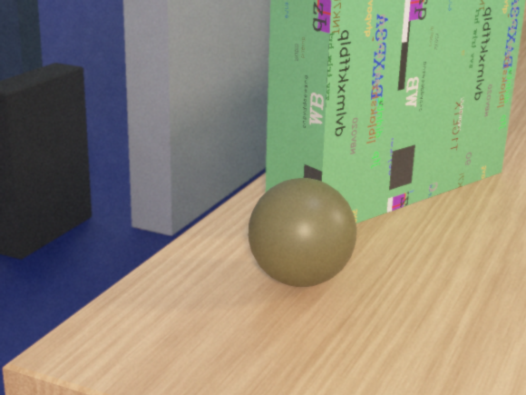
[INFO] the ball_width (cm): 5.8
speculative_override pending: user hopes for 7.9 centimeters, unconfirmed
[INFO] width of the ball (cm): 5.8
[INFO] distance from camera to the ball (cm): 46.9
